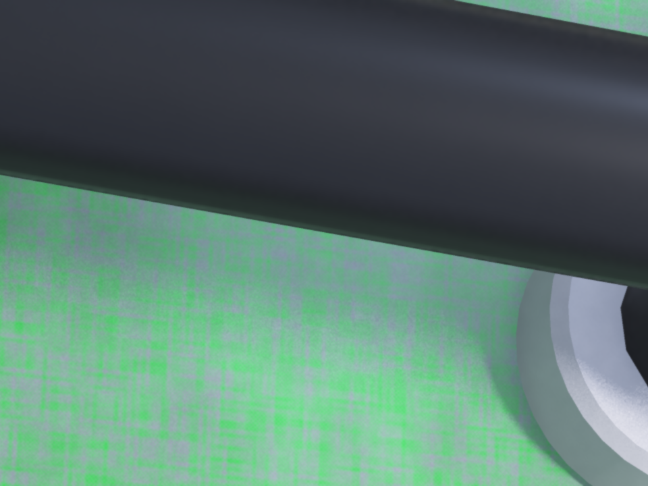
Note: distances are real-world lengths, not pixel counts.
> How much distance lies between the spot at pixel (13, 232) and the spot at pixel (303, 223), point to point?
21.6 centimetres.
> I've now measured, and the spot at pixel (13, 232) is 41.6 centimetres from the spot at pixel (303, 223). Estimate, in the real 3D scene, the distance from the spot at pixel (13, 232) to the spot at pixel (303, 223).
41.6 centimetres.
